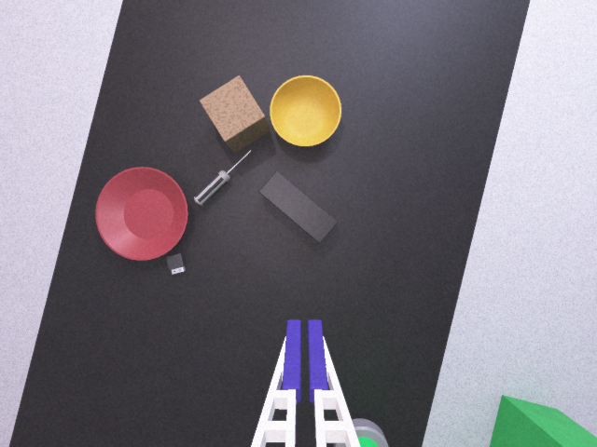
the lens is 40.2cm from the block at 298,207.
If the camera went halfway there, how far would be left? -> 20.1cm
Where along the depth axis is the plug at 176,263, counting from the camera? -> 43.2cm
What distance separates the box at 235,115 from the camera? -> 38.4cm
